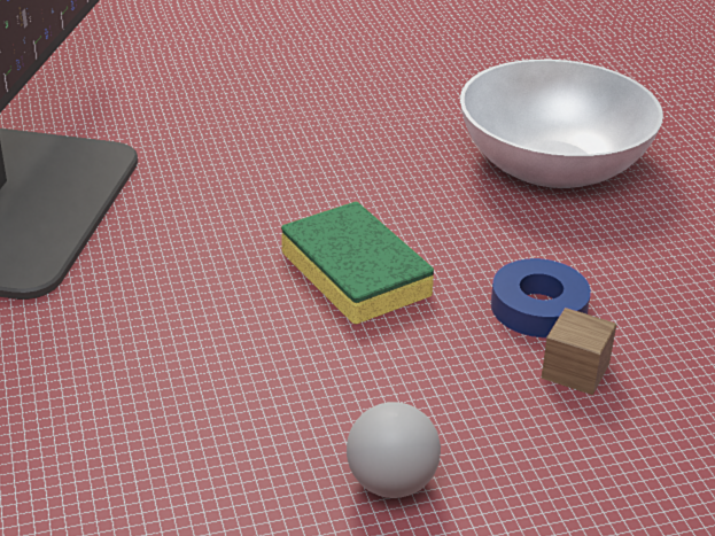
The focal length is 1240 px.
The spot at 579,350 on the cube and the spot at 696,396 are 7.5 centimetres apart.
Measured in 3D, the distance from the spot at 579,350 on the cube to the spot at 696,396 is 7.5 centimetres.
